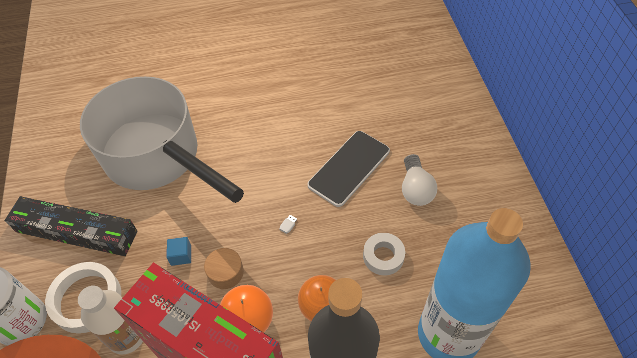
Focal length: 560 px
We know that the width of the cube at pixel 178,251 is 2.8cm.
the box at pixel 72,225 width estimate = 4.4cm.
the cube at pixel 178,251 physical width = 2.8cm.
